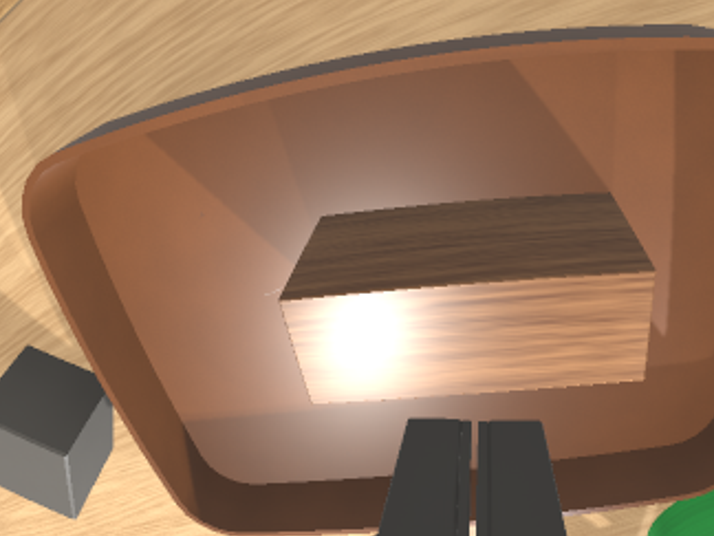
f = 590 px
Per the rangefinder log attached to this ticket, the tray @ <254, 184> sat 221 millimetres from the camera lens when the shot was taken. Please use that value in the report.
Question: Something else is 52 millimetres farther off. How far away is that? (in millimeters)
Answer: 273 millimetres

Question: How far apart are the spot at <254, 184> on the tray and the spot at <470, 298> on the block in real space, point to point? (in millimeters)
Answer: 102 millimetres

